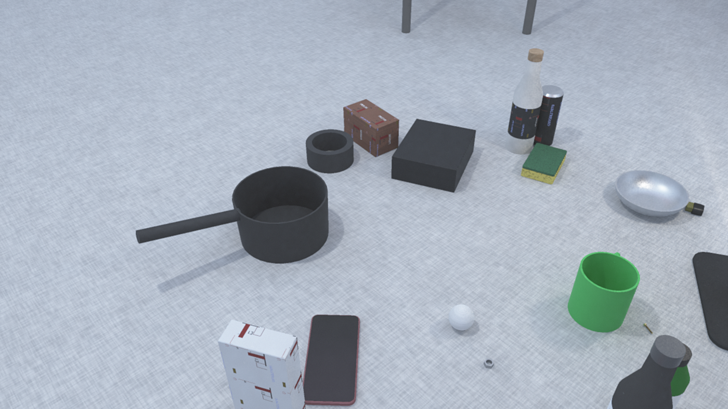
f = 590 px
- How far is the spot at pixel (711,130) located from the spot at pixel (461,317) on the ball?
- 35.5 inches
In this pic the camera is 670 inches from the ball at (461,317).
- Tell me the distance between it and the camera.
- Roughly 35.3 inches. The 670 inches figure must have the wrong number or unit.
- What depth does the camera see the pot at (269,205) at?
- 45.5 inches
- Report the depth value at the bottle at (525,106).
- 48.7 inches
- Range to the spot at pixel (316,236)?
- 41.1 inches
